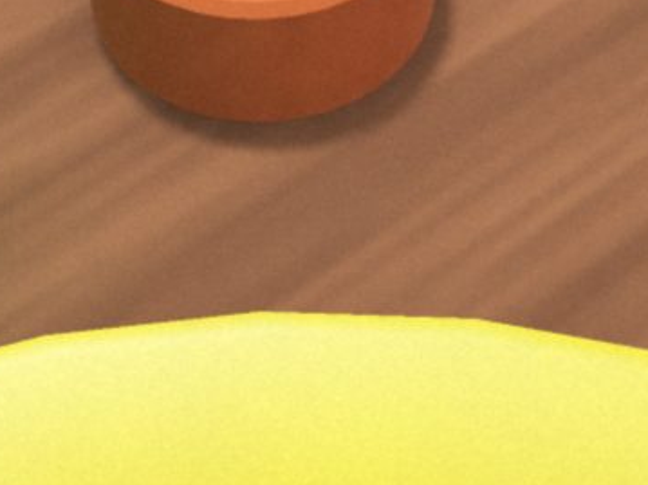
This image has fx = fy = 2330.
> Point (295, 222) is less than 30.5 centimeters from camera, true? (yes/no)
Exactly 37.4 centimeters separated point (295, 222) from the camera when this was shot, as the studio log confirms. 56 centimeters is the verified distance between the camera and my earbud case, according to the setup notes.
no
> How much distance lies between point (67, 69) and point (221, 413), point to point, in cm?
9.5
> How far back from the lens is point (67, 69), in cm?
39.3
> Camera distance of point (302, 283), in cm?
36.7
